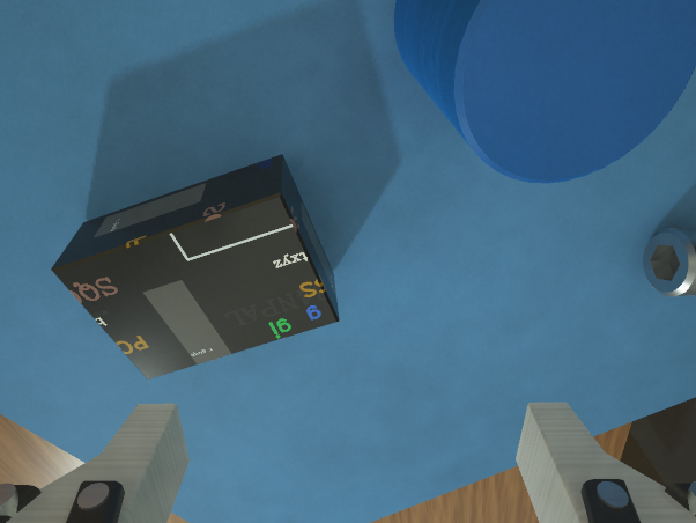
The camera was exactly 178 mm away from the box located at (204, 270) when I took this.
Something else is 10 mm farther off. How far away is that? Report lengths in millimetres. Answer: That would be 188 mm.
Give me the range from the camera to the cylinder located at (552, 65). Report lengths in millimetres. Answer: The distance between the lens and the cylinder located at (552, 65) is 104 mm.
